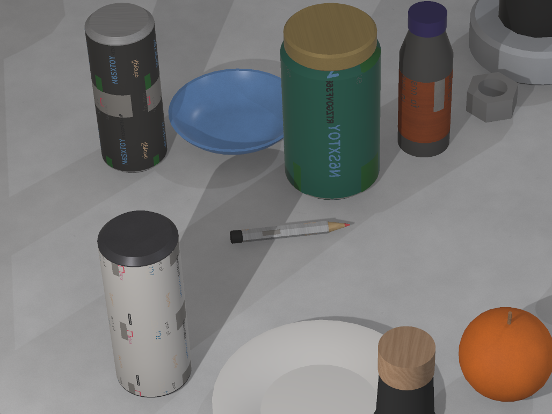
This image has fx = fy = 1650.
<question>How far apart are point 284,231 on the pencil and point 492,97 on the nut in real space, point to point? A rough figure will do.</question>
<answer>I'd say 0.2 m.</answer>
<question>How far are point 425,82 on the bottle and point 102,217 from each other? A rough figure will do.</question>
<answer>Looks like 0.3 m.</answer>
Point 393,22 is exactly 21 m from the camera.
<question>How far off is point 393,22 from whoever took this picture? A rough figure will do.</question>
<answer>21 m can't be right. It looks like about 1.5 m.</answer>
